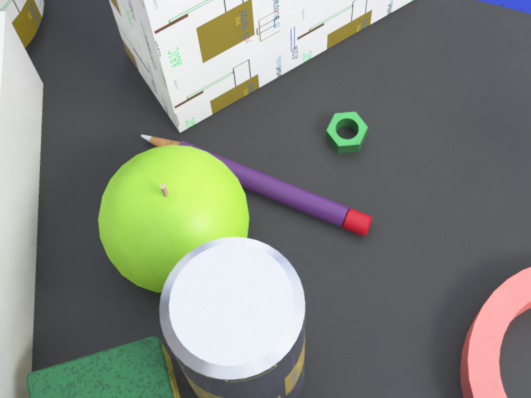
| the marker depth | 50 cm. |
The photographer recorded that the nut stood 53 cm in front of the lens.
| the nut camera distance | 53 cm. |
